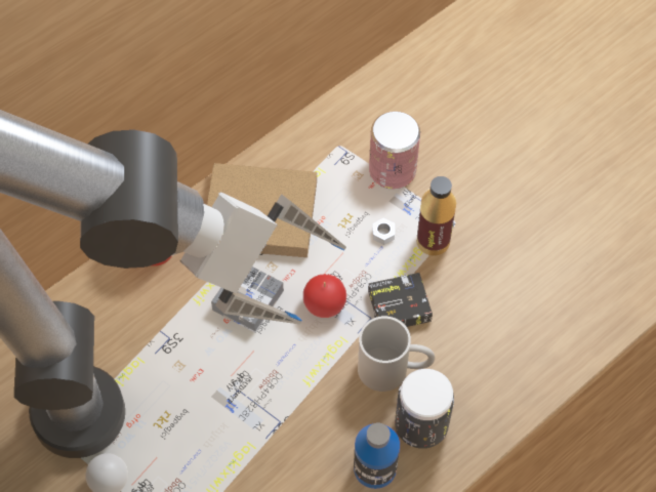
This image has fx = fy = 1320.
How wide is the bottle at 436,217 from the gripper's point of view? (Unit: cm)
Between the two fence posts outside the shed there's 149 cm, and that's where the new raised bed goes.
5
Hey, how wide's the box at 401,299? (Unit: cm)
8
